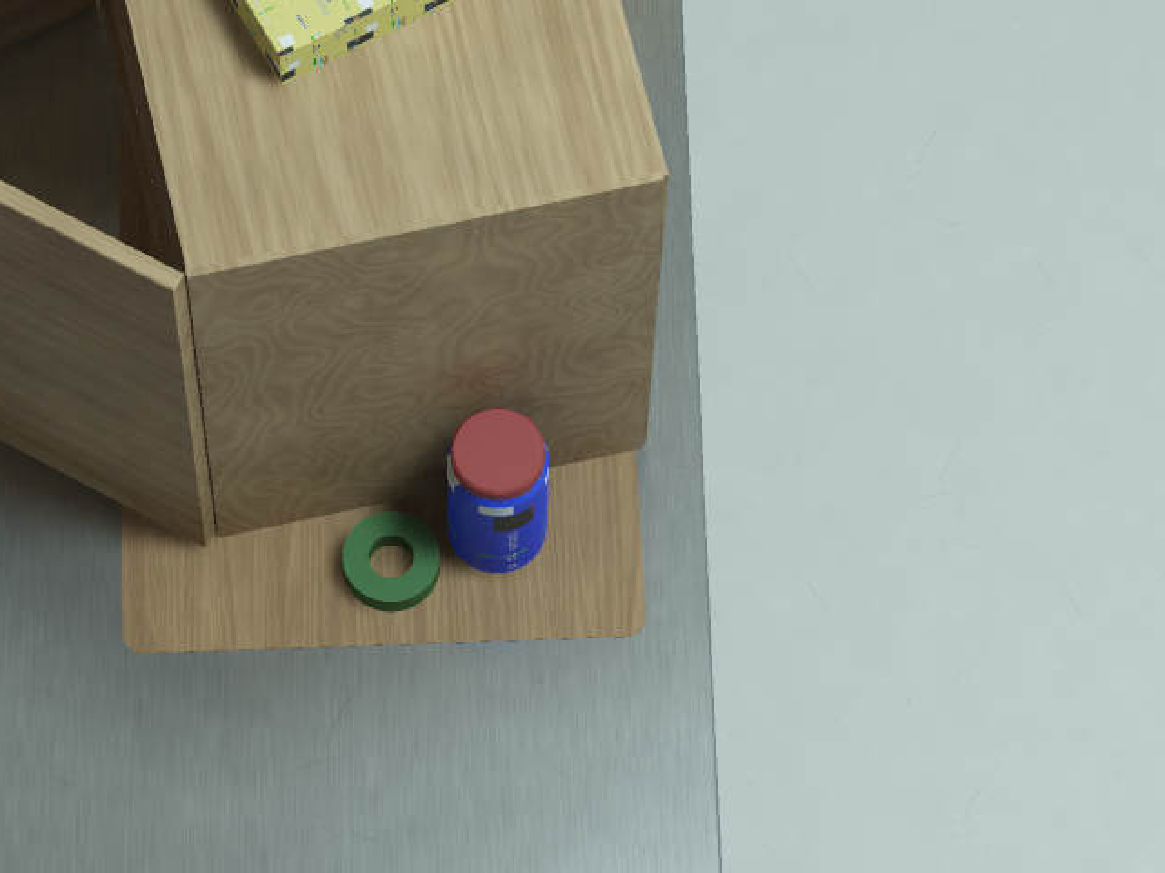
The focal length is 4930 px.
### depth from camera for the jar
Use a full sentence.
The camera is separated from the jar by 334 centimeters.

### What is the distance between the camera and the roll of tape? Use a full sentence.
The roll of tape has a depth from the camera of 346 centimeters.

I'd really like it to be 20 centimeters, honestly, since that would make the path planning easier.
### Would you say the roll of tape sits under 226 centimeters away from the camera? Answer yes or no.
no

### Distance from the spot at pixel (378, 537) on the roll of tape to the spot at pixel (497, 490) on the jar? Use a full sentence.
Measured in 3D, the distance from the spot at pixel (497, 490) on the jar to the spot at pixel (378, 537) on the roll of tape is 15 centimeters.

